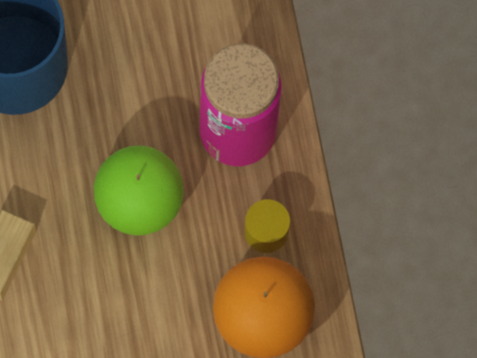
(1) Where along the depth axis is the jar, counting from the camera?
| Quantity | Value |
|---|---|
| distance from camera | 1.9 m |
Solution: 1.9 m from the camera.
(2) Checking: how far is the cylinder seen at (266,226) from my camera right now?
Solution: Depth: 2 m.
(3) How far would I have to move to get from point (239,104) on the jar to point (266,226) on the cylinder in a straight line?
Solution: It comes to 0.1 m.
